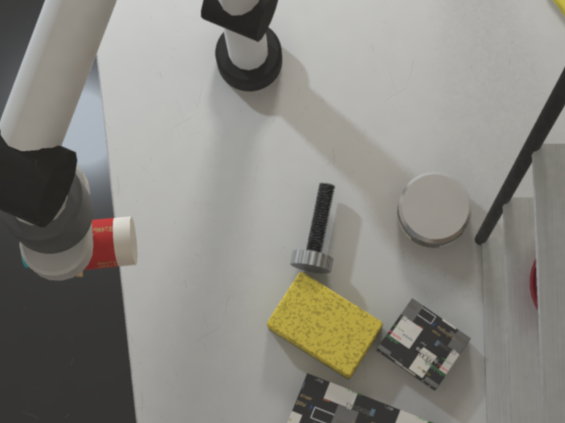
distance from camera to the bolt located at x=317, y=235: 1.52 m.
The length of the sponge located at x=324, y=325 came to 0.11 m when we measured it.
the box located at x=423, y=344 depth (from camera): 1.46 m.
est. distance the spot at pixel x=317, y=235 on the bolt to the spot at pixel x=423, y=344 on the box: 0.17 m.
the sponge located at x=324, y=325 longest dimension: 0.11 m.
